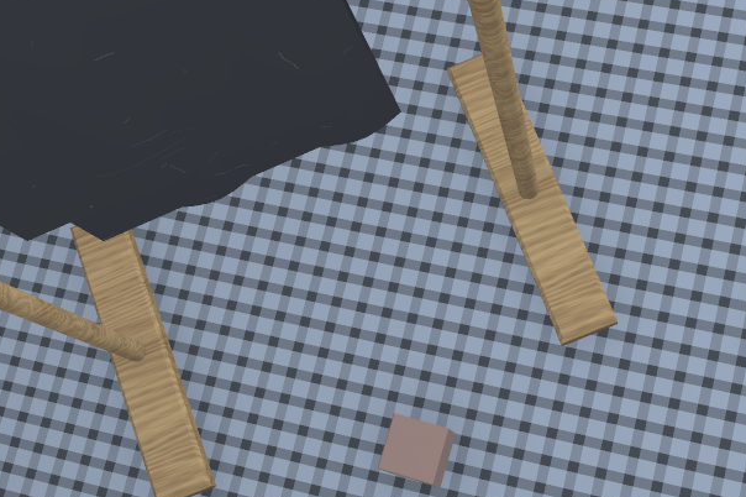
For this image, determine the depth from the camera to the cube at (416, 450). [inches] 22.9
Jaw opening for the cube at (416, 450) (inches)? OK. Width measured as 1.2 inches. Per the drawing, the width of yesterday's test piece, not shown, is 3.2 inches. 1.2
